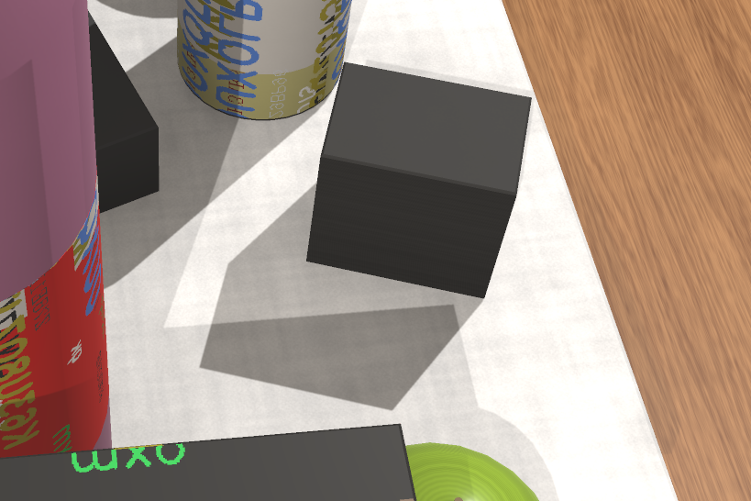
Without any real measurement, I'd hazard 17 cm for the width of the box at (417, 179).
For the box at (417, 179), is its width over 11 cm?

no

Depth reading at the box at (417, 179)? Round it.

52 cm

